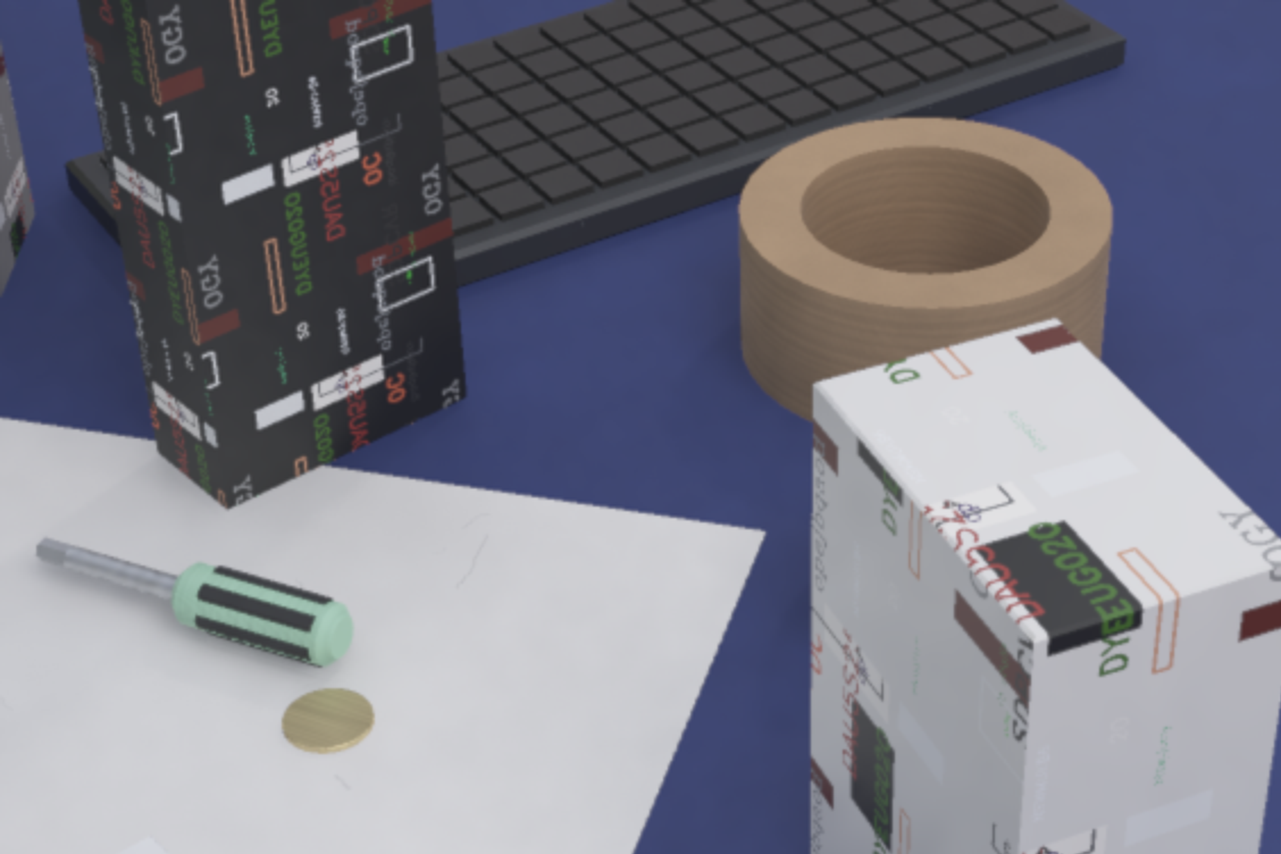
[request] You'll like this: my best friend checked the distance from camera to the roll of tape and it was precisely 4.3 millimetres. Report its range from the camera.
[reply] I think there's been a mix-up: it looks like 862 millimetres, not 4.3 millimetres.
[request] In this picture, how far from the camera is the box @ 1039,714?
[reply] approximately 506 millimetres
